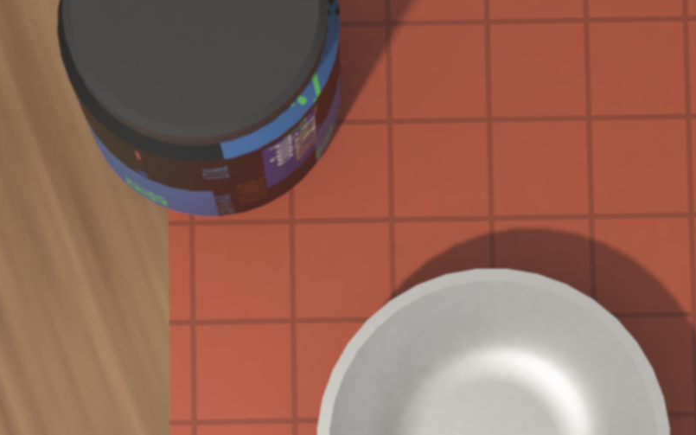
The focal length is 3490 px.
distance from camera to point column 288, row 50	78.5 cm
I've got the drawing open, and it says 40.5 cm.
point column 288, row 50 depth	40.5 cm
